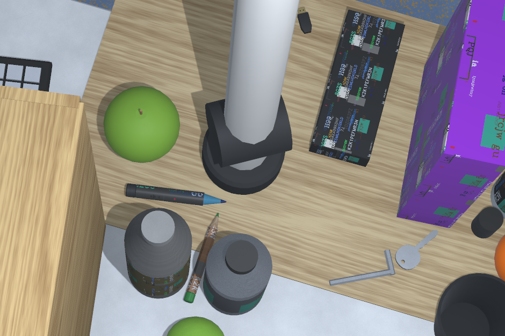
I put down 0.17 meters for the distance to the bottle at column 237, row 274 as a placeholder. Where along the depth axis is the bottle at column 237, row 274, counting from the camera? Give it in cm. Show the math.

Actual span ≈ 6.1 cm
Edges: (206, 264), (267, 284)
Span in pixels = √((267 − 206)² + (284 − 264)²) = 64 px
Focal length ≈ 1330 px
Distance = focal length × actual span ÷ span in pixels = 1330 × 6.1 ÷ 64 = 126.8 cm
